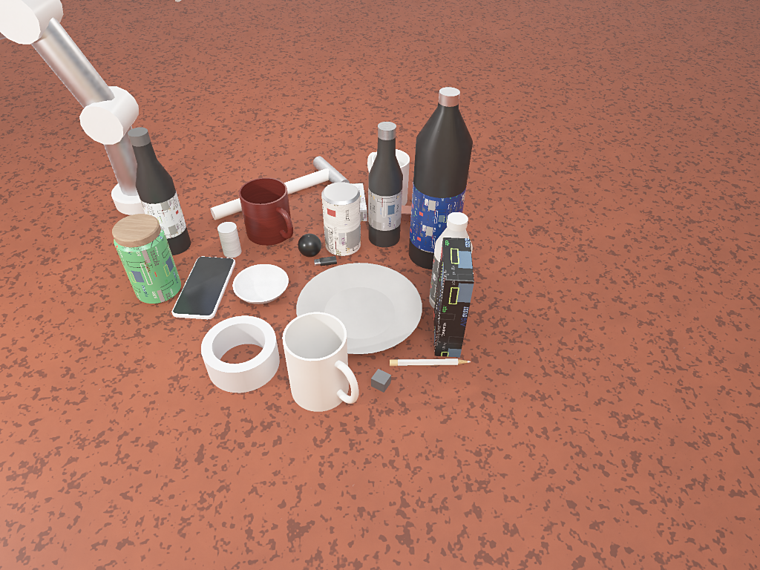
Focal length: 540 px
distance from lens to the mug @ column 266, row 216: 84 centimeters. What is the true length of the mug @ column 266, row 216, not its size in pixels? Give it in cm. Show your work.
Depth = 84.0 cm (as stated)
Opposite edges: (261, 178), (271, 244)
Size in pixels = √((271 - 261)² + (244 - 178)²) = 67 px
Physical size = depth × size in pixels / focal length = 84.0 × 67 / 540 = 10.4 cm
